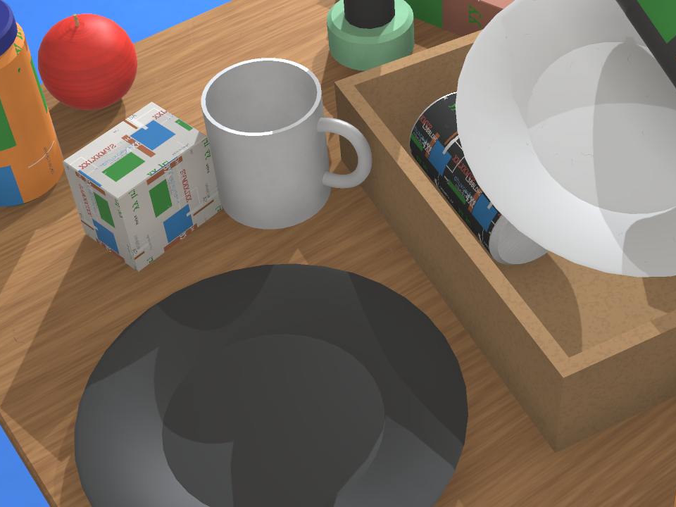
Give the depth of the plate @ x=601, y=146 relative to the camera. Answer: About 80cm
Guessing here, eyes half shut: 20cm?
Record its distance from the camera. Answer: About 80cm
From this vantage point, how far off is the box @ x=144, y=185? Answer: About 82cm
